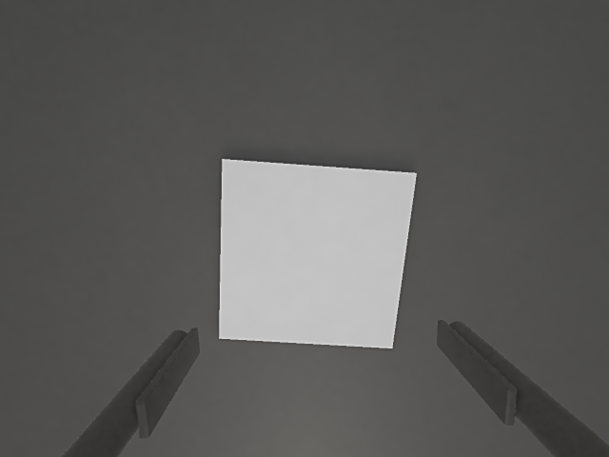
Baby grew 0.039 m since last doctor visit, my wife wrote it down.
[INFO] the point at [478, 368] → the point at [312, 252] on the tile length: 0.099 m.
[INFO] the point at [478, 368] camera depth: 0.082 m.
